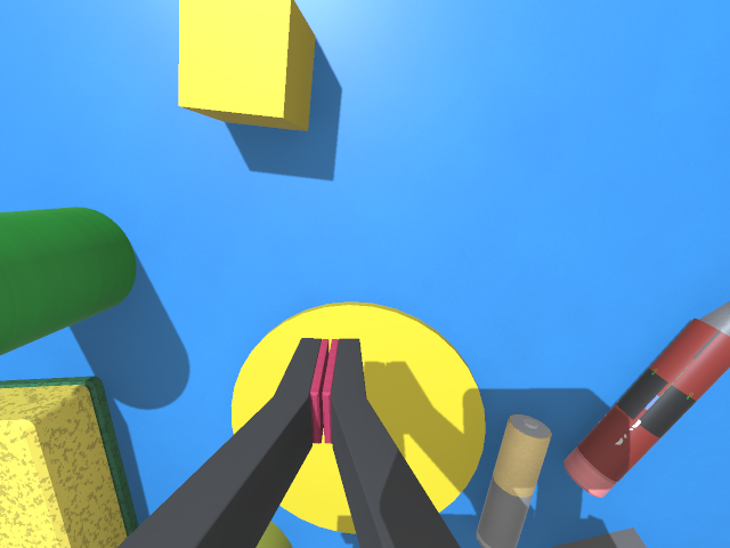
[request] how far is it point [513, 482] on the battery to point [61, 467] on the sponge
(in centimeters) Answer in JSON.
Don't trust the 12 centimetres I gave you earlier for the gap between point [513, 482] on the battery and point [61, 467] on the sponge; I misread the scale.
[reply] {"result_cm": 15.5}
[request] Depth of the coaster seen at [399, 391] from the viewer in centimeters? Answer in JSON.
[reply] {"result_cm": 14.5}
